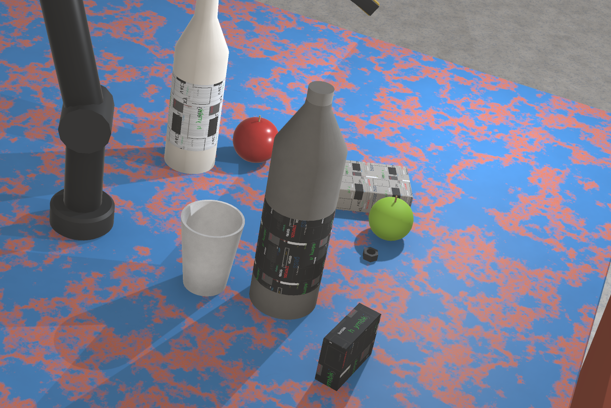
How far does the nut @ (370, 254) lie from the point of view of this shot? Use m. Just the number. 1.53
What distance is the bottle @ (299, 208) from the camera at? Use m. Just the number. 1.31
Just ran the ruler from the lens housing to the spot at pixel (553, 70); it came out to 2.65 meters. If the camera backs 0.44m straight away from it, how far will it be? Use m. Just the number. 3.09
